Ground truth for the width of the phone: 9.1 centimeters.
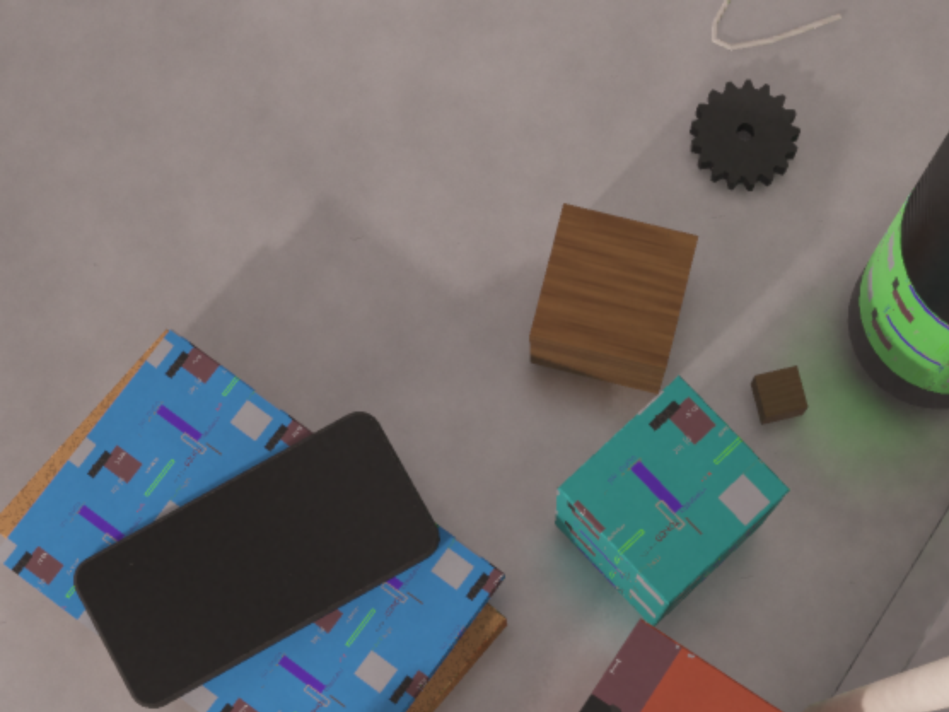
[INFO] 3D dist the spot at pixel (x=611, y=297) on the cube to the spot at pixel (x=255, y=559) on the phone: 24.5 centimeters
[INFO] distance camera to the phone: 117.8 centimeters
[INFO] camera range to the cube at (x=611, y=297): 121.5 centimeters
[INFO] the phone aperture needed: 9.1 centimeters
